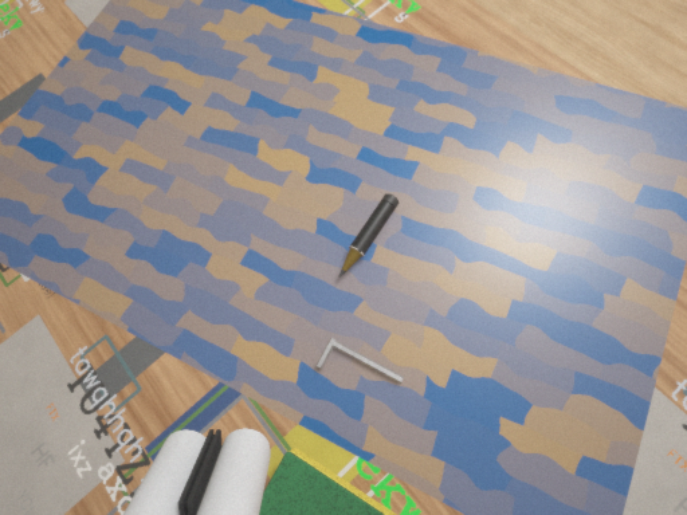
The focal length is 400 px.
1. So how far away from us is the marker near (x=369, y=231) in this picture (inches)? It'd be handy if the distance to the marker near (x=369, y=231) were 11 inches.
13.7 inches.
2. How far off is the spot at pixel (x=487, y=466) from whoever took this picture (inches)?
11.7 inches.
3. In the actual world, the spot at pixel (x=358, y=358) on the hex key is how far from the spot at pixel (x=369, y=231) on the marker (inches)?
4.2 inches.
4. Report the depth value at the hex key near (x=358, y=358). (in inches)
12.8 inches.
